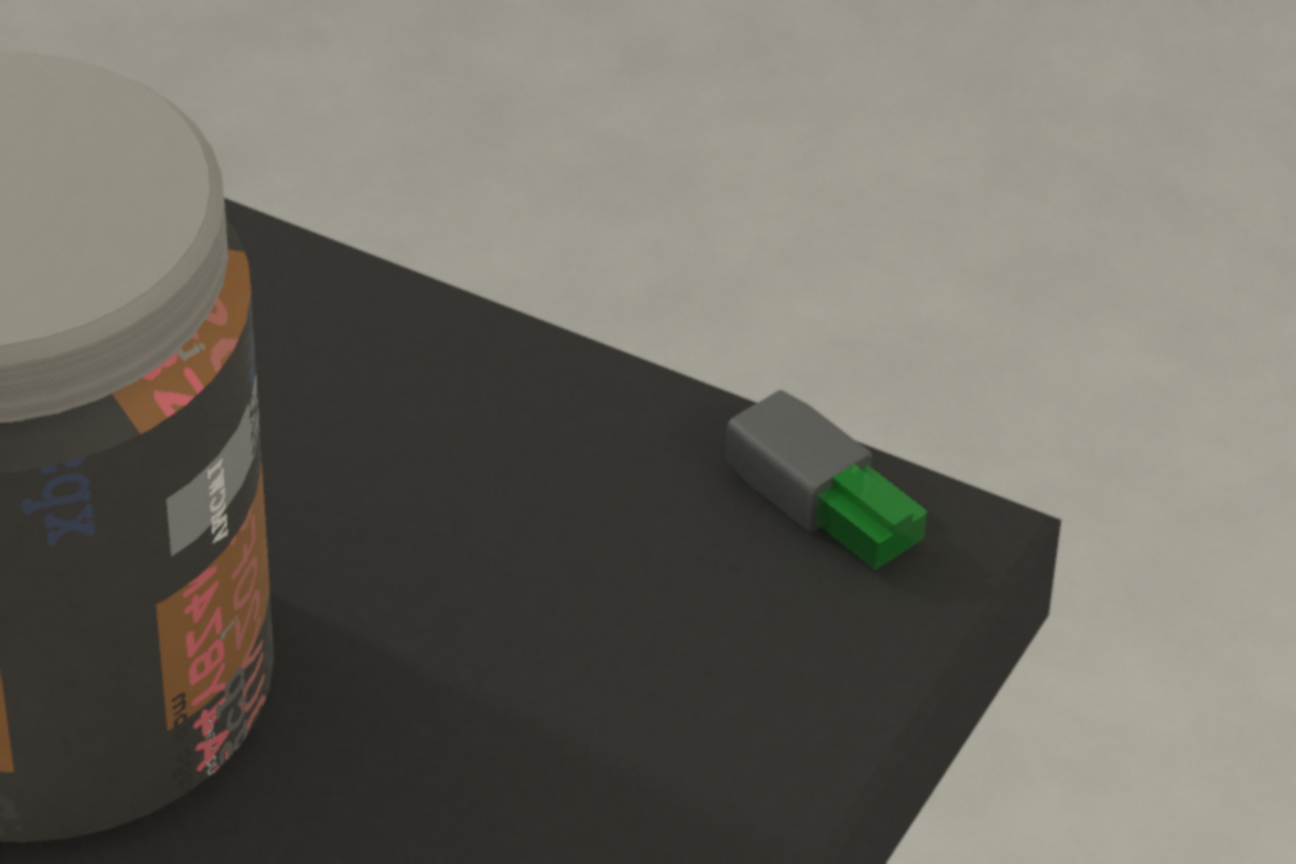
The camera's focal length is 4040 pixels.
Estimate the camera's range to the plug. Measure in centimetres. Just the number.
68.5

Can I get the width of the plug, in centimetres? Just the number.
1.7

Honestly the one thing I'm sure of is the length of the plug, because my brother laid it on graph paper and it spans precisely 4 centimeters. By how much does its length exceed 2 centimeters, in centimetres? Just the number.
2

